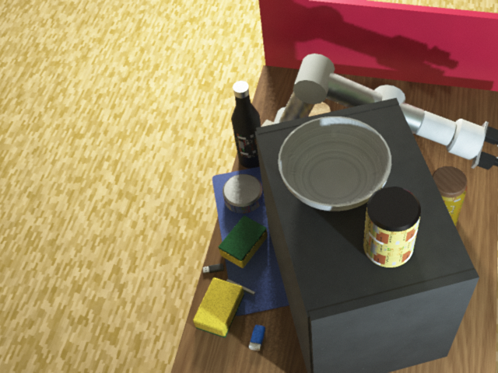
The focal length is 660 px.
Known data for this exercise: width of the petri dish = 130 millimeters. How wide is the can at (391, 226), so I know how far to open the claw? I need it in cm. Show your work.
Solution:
Distance ~ 90.3 cm
Opposite edges: (365, 224), (416, 229)
Size in the image = sqrt((416 - 365)**2 + (229 - 224)**2) = 51 px
True size = distance * size in the image / focal length = 90.3 * 51 / 660 = 7.0 cm
